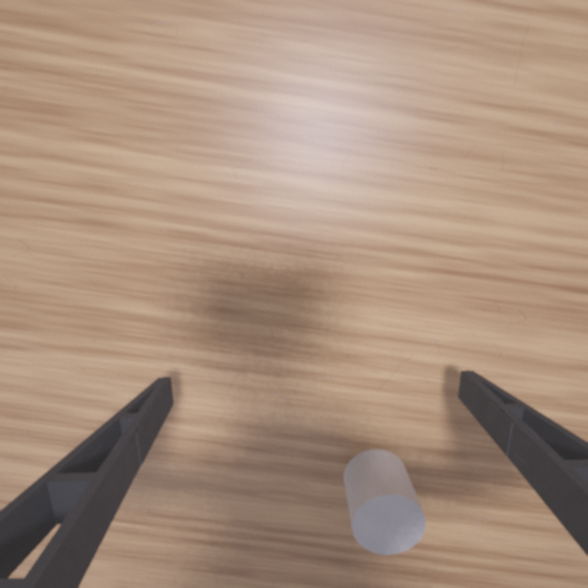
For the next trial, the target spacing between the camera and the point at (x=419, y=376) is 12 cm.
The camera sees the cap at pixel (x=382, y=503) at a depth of 14 cm.
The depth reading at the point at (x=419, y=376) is 15.6 cm.
